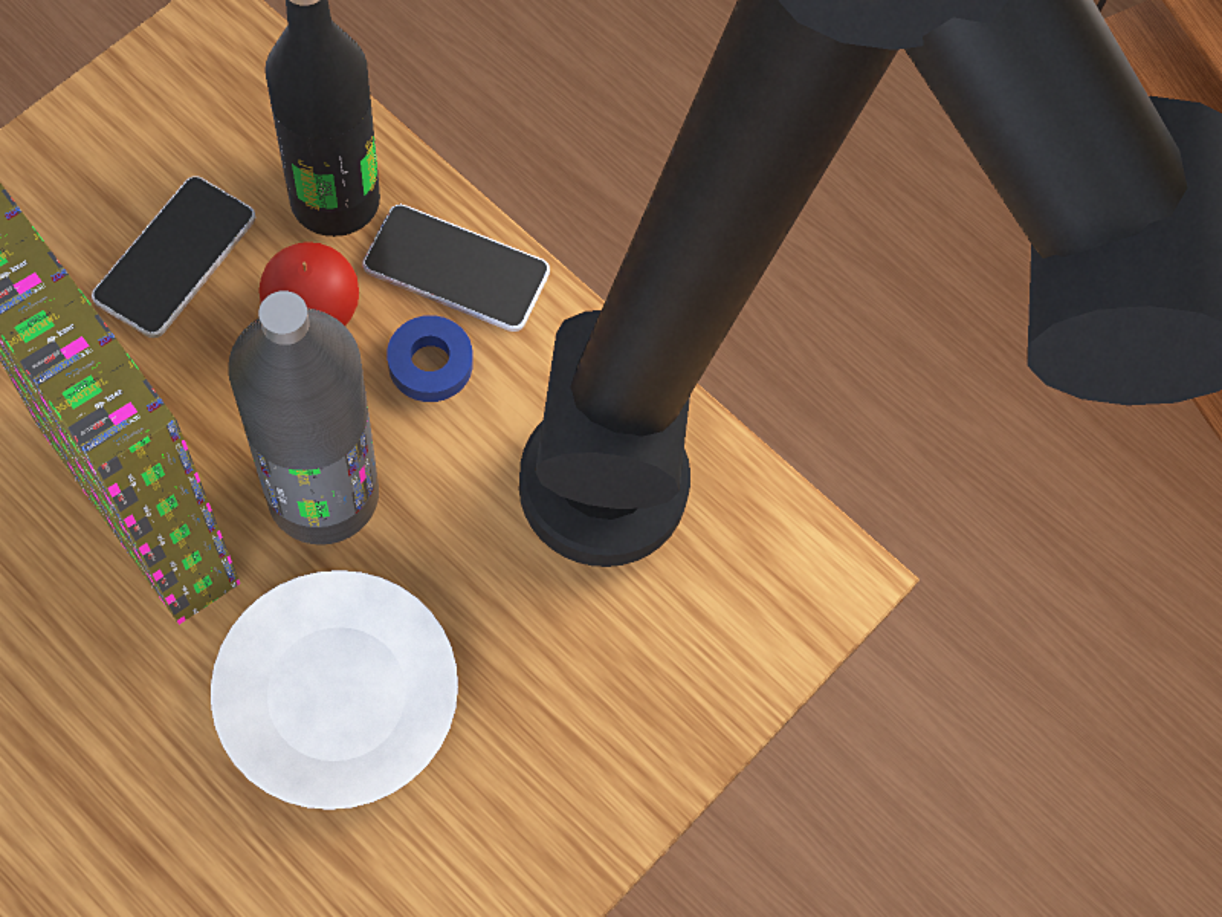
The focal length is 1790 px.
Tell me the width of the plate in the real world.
around 18 centimeters

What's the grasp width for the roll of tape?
around 6.7 centimeters

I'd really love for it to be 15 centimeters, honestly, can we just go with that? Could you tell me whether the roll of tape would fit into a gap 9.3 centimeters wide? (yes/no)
yes

